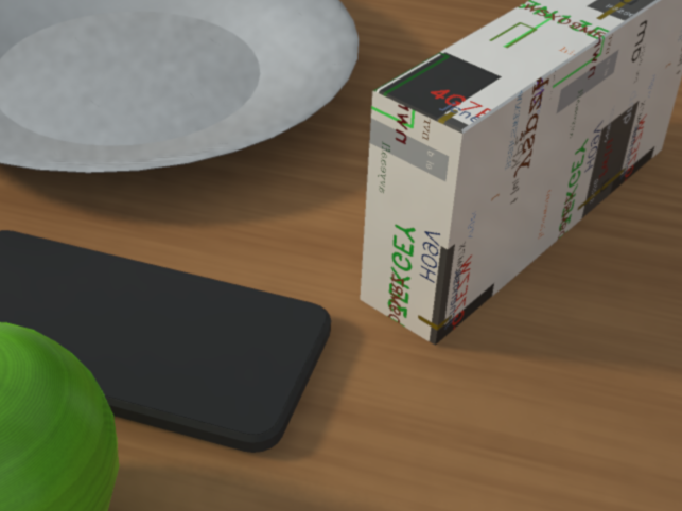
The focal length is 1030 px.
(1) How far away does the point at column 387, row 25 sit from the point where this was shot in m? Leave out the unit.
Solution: 0.569
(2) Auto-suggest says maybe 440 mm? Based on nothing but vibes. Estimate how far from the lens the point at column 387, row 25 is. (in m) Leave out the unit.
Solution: 0.569
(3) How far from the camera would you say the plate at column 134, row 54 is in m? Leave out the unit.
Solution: 0.526
